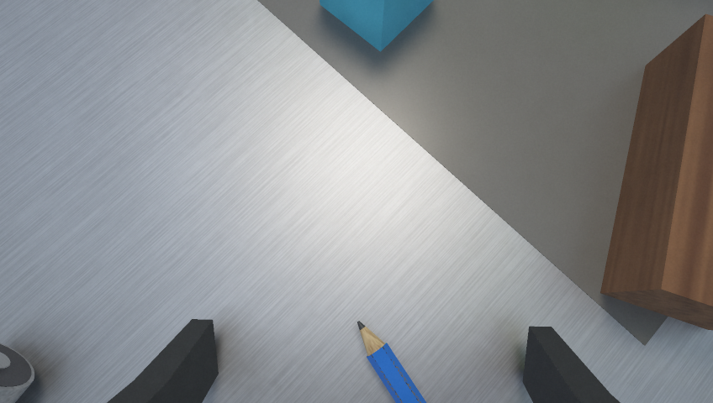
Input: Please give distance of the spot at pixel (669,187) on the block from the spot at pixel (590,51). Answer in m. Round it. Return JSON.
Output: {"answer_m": 0.07}
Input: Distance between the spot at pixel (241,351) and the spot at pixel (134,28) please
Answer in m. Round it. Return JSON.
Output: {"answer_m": 0.14}
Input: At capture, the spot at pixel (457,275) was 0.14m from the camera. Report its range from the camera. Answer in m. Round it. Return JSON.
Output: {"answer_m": 0.14}
